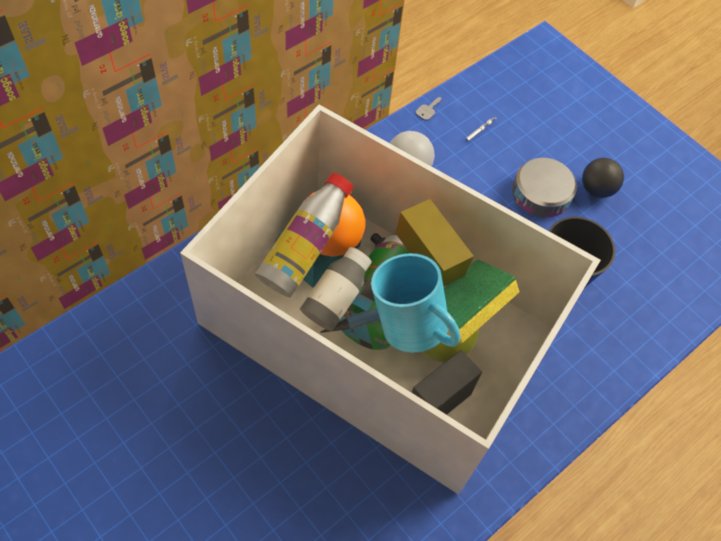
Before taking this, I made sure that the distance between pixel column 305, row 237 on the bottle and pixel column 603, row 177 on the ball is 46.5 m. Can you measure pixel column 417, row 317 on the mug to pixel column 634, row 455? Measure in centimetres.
121 cm
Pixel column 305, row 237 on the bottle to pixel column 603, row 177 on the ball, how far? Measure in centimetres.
About 46.5 cm, going by the photo. Is 46.5 m a typo?
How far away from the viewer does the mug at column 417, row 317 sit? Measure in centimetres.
82.5 cm
